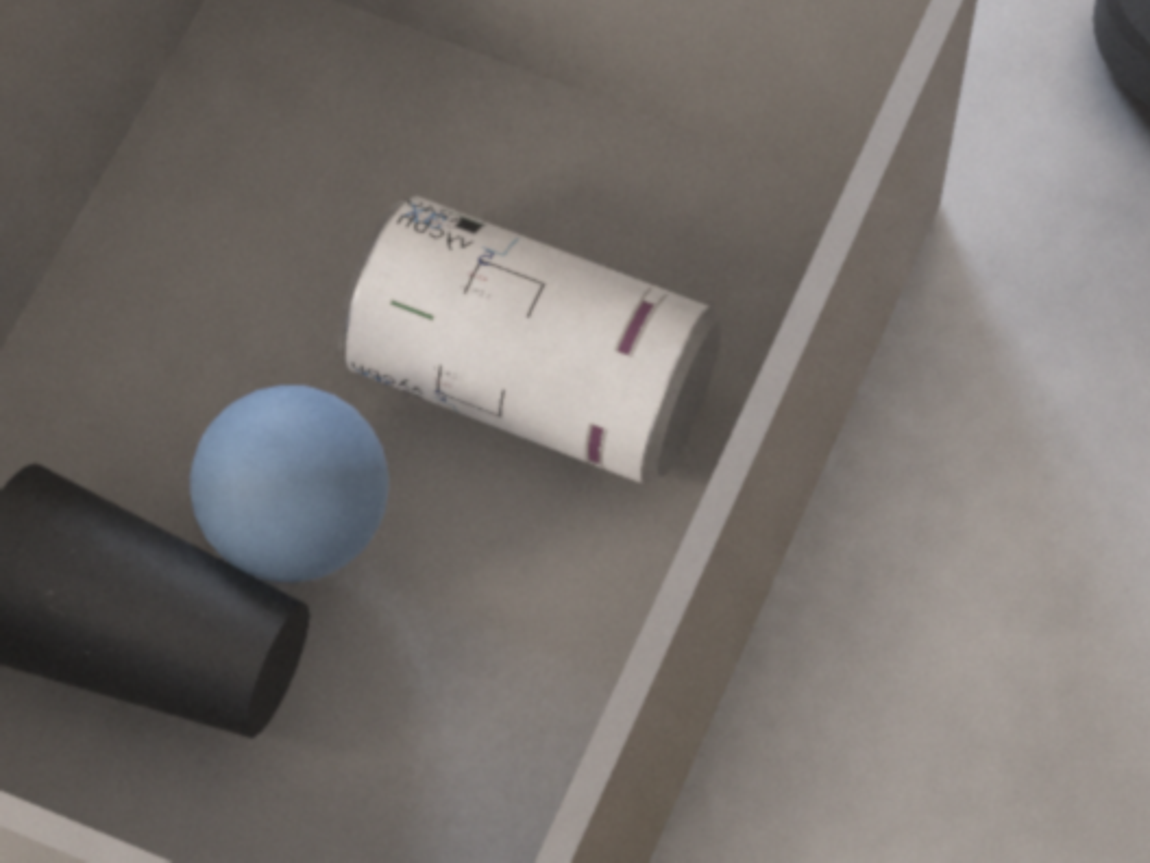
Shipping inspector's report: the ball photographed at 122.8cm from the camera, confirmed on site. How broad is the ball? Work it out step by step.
Distance = 122.8 cm, as given
Edge pixels: (204, 440), (375, 526)
Size in the image = sqrt((375 - 204)^2 + (526 - 440)^2) = 191 px
Focal length: about 3410 px
Physical size = distance * size in the image / focal length = 122.8 * 191 / 3410 = 6.9 cm
